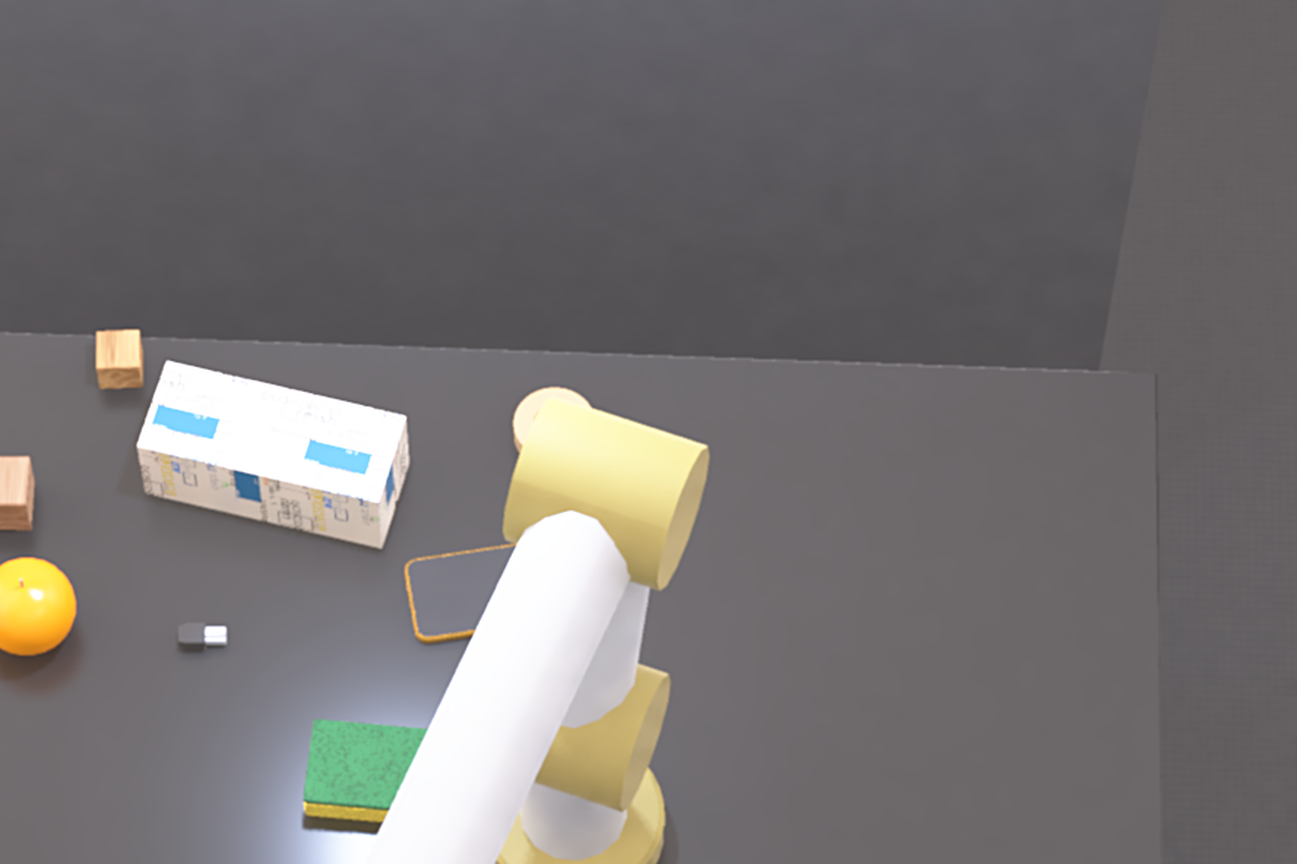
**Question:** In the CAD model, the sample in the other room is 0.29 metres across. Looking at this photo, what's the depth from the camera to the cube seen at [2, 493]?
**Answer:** Its depth is about 3.83 metres.

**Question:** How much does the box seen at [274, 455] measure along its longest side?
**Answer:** around 0.2 metres

